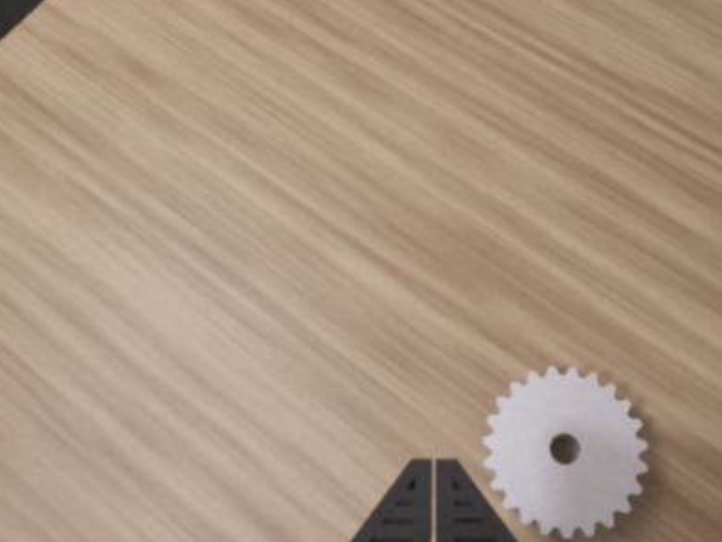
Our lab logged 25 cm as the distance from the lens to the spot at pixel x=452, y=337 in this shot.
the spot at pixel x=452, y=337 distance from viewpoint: 25 cm
